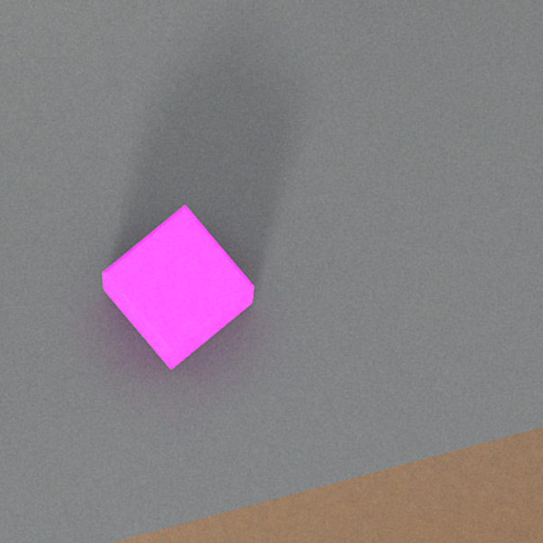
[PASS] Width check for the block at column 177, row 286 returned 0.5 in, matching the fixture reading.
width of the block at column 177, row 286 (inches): 0.5
